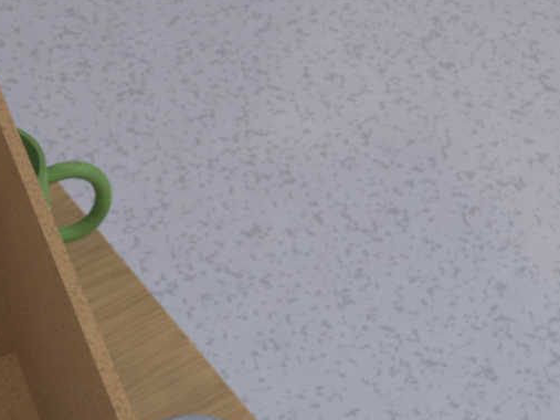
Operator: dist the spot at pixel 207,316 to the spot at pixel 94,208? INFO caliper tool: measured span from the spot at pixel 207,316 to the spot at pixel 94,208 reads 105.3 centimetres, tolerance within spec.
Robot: 105.3 centimetres
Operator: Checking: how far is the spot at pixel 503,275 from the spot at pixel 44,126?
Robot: About 64.5 centimetres
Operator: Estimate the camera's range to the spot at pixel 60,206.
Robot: About 83.5 centimetres
